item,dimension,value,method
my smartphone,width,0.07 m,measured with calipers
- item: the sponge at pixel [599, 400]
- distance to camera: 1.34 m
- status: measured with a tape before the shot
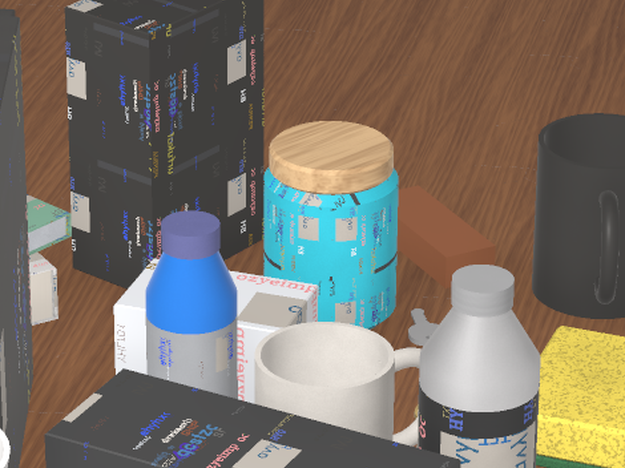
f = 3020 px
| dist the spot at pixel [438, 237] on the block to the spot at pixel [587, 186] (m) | 0.1 |
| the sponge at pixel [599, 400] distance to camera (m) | 1.34 |
